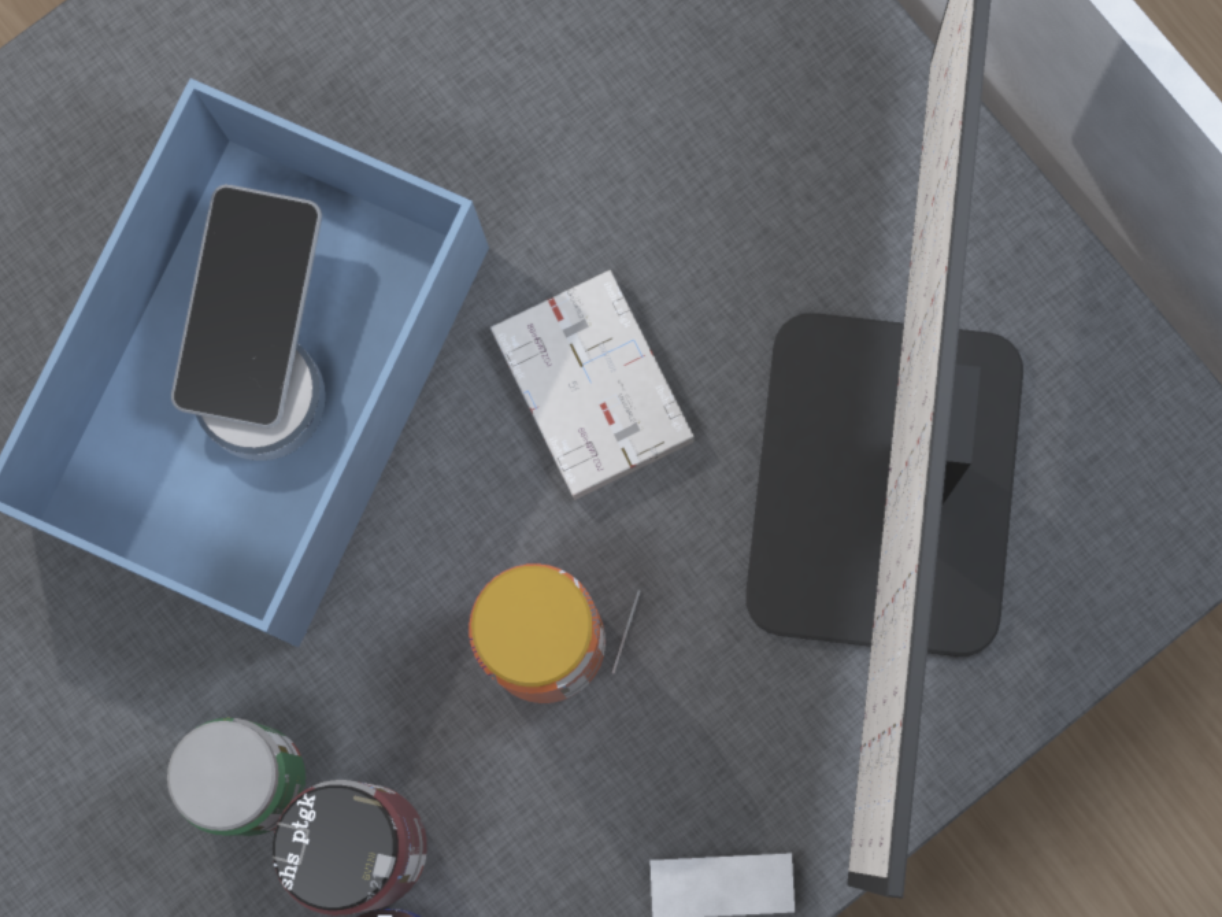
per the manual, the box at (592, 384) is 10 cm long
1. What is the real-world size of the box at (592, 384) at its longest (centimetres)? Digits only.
10
